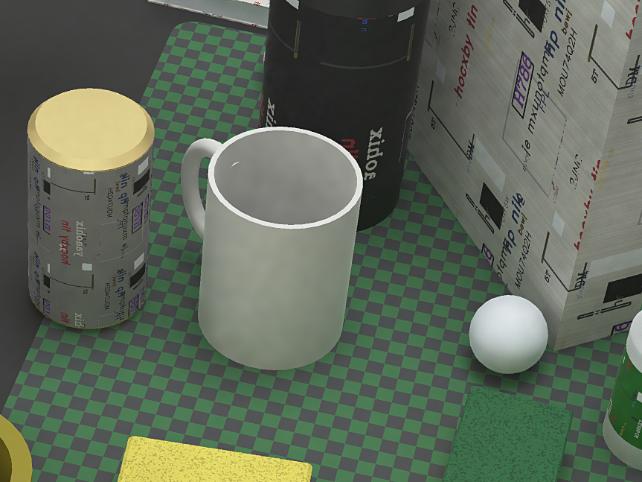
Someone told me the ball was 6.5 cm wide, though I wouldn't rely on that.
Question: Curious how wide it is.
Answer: about 4.2 cm

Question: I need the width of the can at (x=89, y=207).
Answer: about 6.5 cm

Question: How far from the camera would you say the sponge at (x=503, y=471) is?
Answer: about 104.3 cm

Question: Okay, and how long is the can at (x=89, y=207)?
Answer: about 13.3 cm

